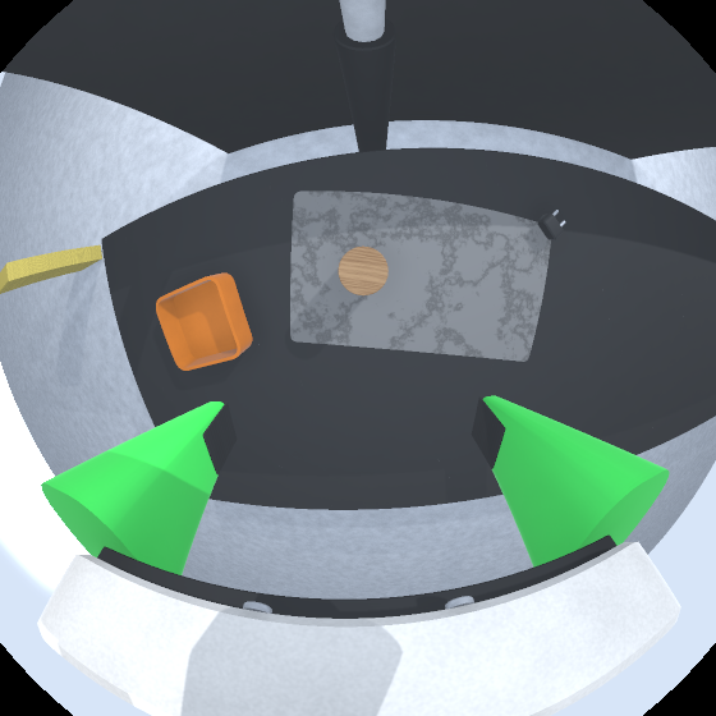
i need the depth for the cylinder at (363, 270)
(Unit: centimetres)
That's 28.9 centimetres.

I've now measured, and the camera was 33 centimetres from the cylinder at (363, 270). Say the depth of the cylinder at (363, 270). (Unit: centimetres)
33 centimetres, going by the figure you gave.

